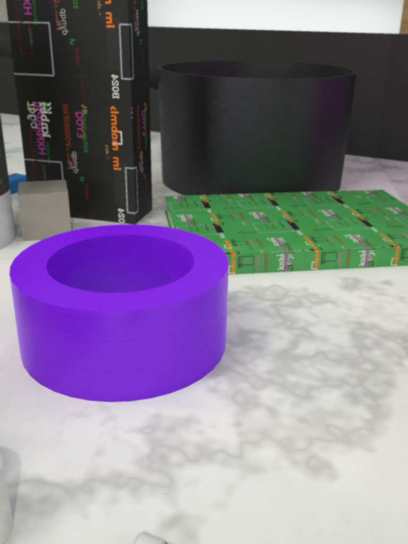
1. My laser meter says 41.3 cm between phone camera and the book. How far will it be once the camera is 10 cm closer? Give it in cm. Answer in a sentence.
That would be 31.3 cm.
